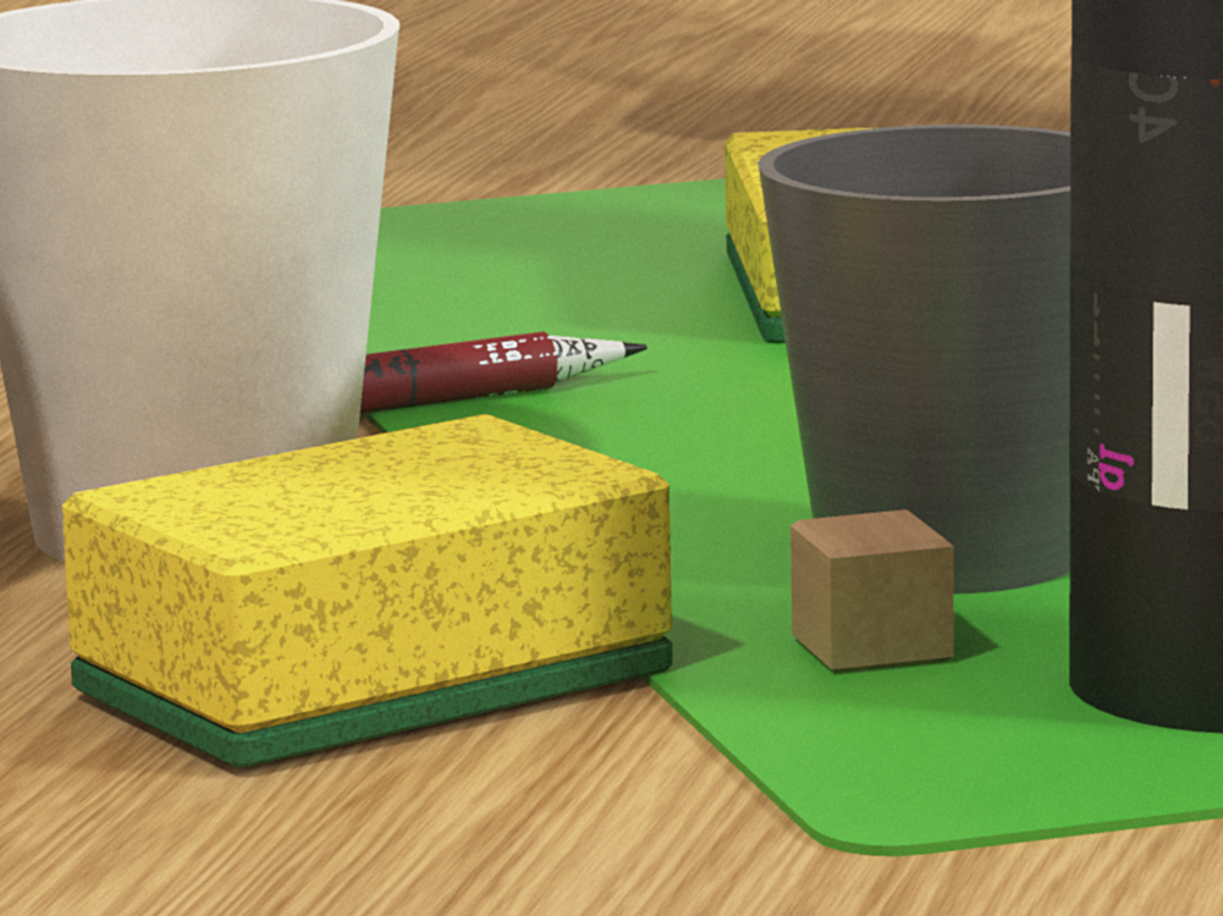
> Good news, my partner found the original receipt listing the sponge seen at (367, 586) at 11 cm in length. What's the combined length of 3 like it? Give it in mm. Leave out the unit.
330
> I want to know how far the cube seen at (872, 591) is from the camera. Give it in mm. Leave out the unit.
896
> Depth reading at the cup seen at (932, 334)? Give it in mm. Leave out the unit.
925
